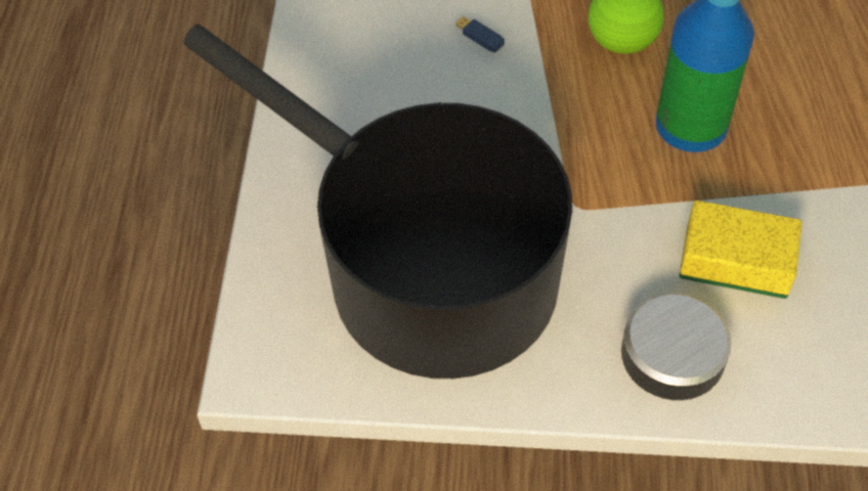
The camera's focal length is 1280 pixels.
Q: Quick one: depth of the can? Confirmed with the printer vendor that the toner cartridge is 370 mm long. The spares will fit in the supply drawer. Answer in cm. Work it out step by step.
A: True size ~ 8.3 cm
Endpoints: (625, 330), (726, 363)
Size in pixels = sqrt((726 - 625)**2 + (363 - 330)**2) = 106 px
Depth = focal length * true size / size in pixels = 1280 * 8.3 / 106 = 100.2 cm
